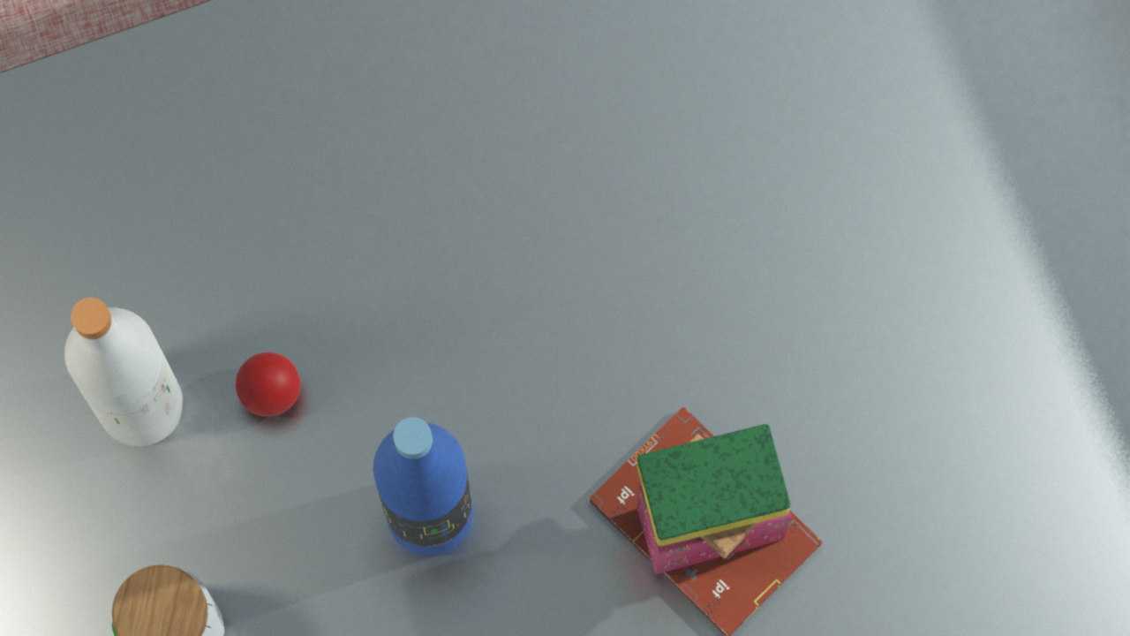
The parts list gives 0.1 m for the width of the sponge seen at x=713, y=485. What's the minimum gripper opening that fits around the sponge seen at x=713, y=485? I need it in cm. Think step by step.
Real size = 10.0 cm (as stated)
Answer: 10.0 cm
